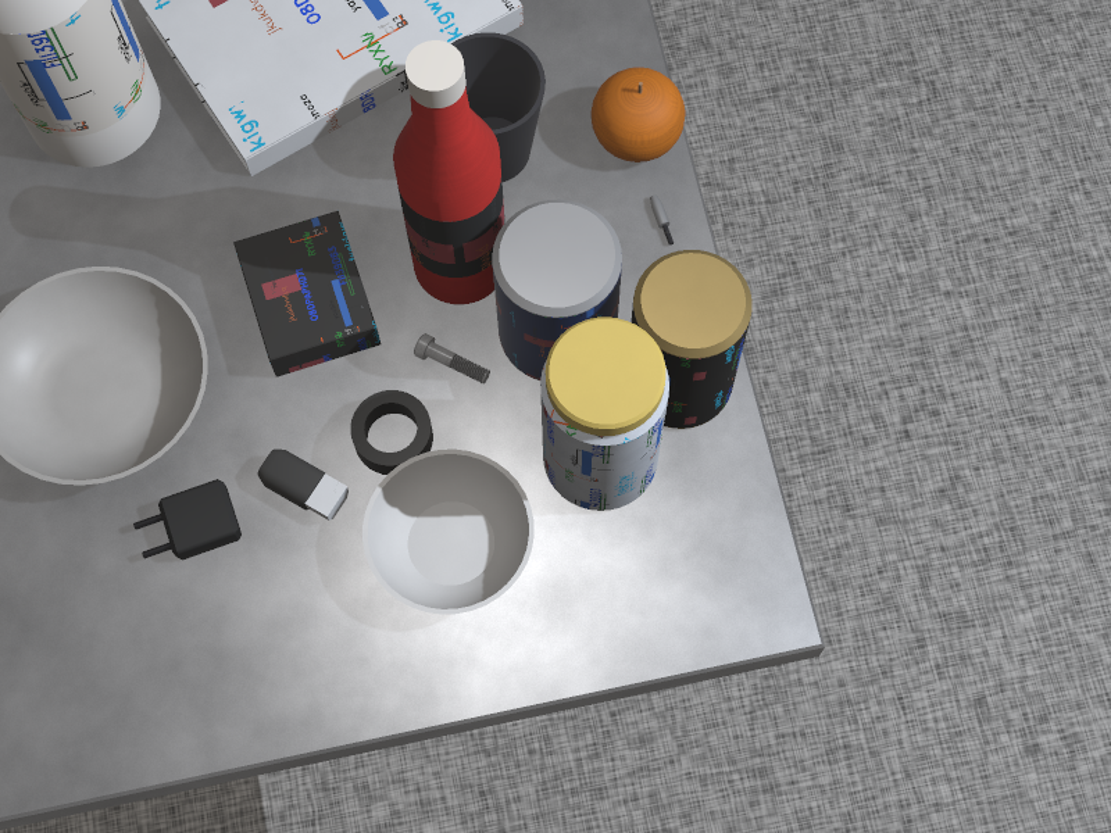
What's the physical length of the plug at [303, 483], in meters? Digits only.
0.053
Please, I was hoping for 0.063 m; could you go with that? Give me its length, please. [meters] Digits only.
0.053
